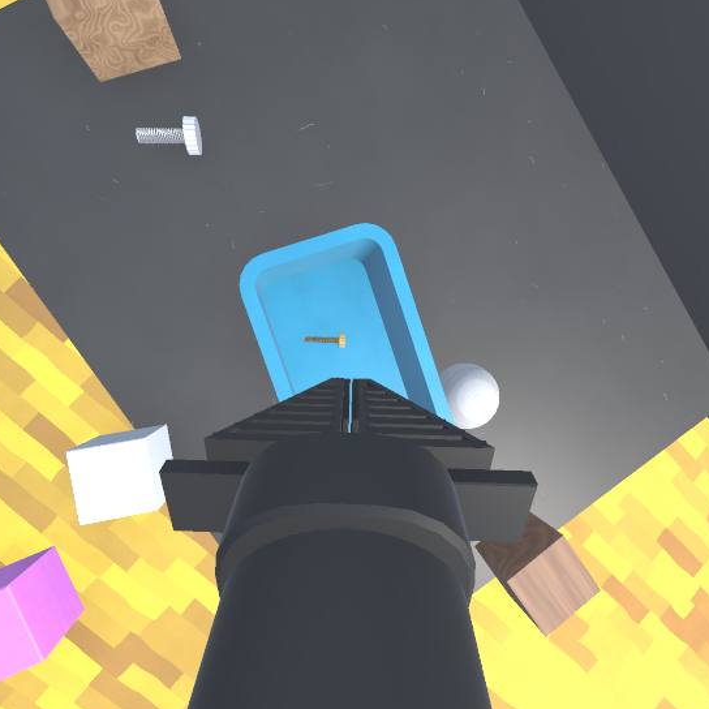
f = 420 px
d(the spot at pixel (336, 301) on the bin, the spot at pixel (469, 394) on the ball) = 3.8in
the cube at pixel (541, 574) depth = 9.4in
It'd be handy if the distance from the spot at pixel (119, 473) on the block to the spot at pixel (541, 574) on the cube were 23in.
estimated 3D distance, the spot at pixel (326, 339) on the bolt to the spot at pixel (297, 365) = 0.9in
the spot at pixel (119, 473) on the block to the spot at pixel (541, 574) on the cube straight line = 9.3in
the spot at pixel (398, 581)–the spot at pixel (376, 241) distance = 6.7in
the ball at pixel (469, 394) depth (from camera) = 9.2in
